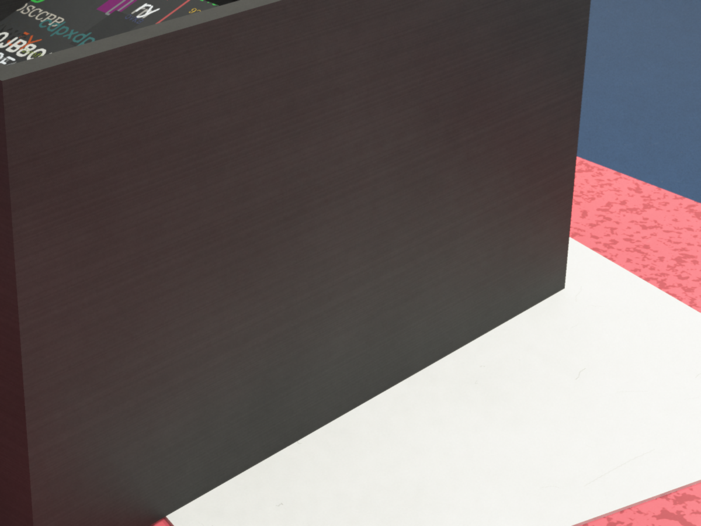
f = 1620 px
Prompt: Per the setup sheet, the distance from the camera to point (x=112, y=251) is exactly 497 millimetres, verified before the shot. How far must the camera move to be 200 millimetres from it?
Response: 297 millimetres

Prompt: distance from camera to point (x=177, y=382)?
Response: 539 millimetres

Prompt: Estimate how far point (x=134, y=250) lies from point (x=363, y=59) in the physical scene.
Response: 115 millimetres

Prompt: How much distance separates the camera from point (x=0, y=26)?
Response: 634 millimetres

